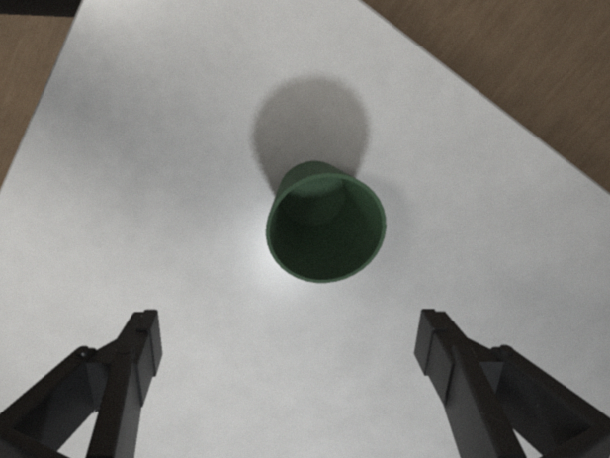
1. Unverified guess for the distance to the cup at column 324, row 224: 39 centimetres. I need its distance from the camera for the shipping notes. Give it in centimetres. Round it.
42 centimetres
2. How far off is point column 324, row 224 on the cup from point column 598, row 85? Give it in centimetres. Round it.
105 centimetres
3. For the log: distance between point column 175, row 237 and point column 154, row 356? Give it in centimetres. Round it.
25 centimetres
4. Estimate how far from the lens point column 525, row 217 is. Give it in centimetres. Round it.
45 centimetres
